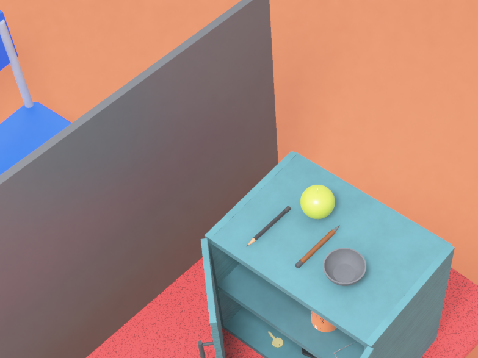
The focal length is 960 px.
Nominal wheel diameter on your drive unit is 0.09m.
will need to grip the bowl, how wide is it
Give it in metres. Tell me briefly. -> The width across the bowl works out to 0.09m.
